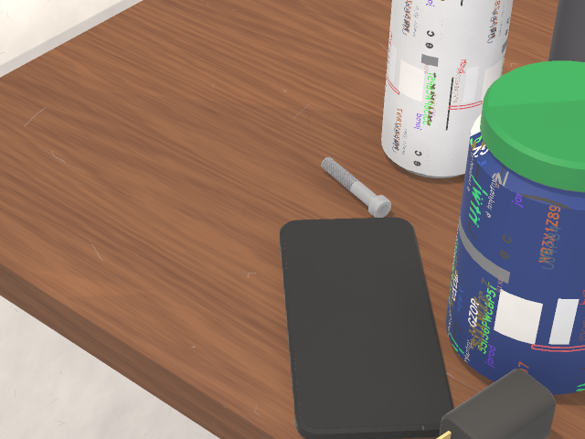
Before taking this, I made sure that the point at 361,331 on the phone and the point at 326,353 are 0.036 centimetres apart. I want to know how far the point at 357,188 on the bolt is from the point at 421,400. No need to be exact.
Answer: Somewhere around 16 centimetres.
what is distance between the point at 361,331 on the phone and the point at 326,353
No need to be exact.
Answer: 0.036 centimetres can't be right. It looks like about 2 centimetres.
